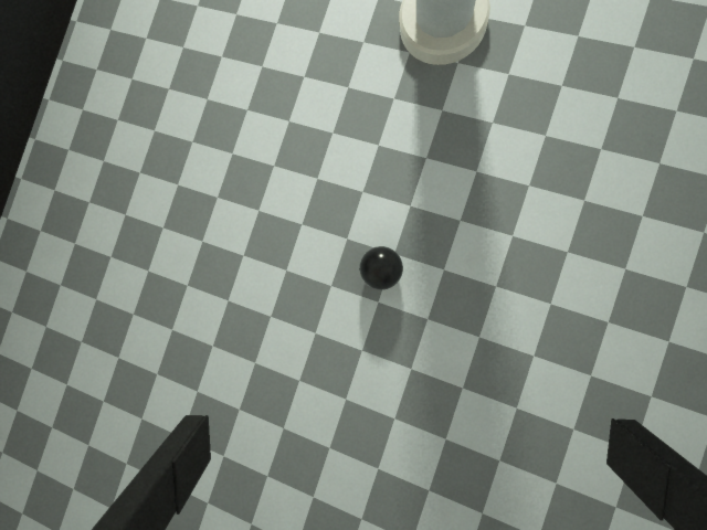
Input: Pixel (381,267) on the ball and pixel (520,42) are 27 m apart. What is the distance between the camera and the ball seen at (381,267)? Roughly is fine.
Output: 36 centimetres
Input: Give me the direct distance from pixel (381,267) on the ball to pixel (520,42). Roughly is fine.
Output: That 27 m doesn't fit this picture. I'd estimate 27 centimetres.
